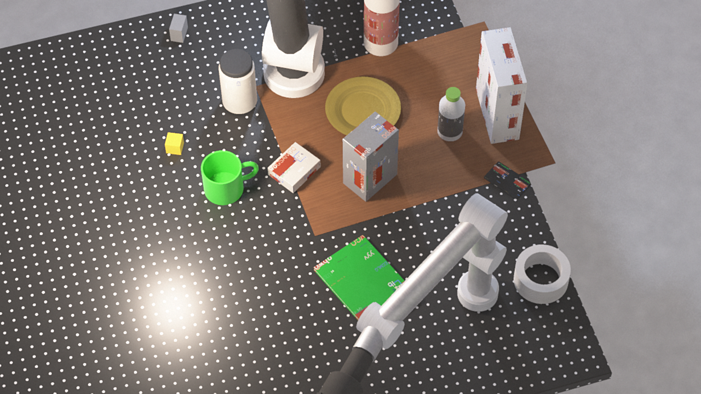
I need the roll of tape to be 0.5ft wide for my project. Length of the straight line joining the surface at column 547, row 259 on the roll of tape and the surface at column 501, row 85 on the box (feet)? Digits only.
1.2

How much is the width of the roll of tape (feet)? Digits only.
0.4

